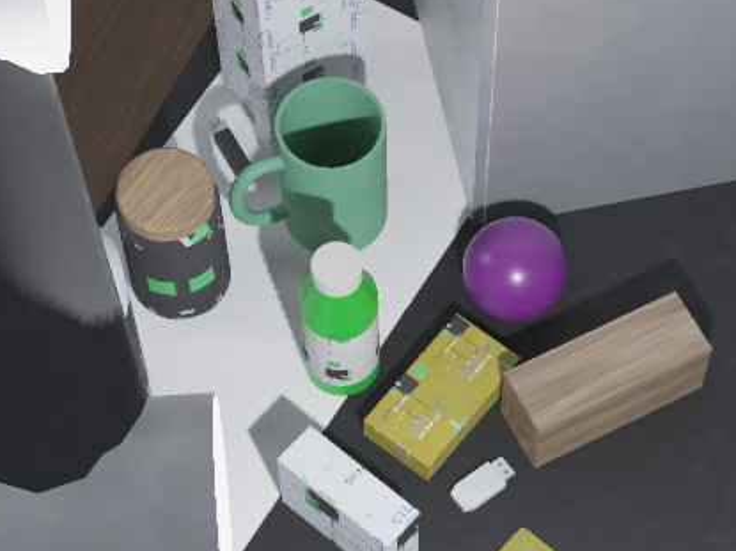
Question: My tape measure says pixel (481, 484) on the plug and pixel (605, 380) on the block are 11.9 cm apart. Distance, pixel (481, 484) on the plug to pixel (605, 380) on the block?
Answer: 11.9 cm

